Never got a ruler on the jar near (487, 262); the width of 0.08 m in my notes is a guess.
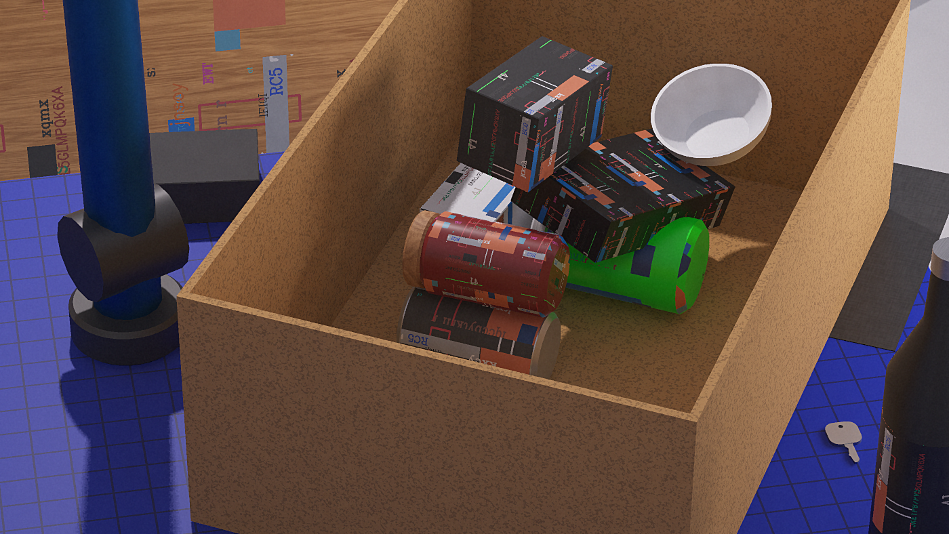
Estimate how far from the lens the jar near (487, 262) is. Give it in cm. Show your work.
Actual size ≈ 6.7 cm
Endpoints: (477, 302), (494, 221)
Apparent size = √((494 - 477)² + (302 - 221)²) = 83 px
Focal length ≈ 3120 px
Distance from the camera = focal length × actual size / apparent size = 3120 × 6.7 / 83 = 251.9 cm
